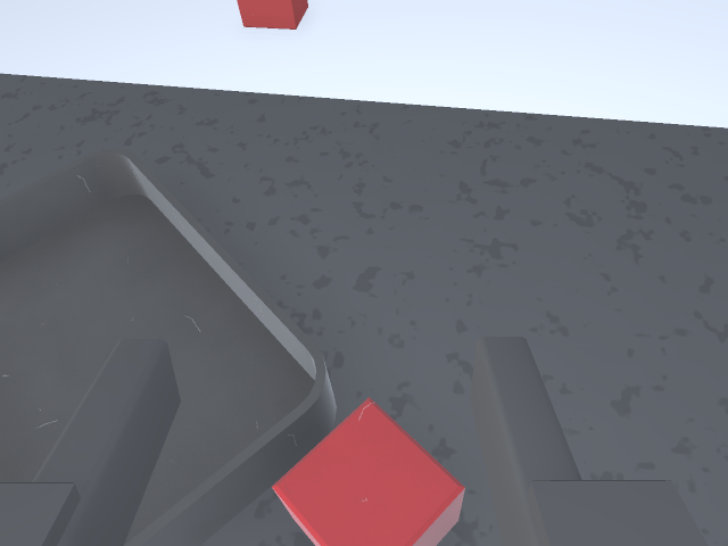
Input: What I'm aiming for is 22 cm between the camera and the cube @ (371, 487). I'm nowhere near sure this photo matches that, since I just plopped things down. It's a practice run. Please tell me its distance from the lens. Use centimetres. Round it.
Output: 17
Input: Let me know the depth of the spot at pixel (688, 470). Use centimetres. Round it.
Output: 20
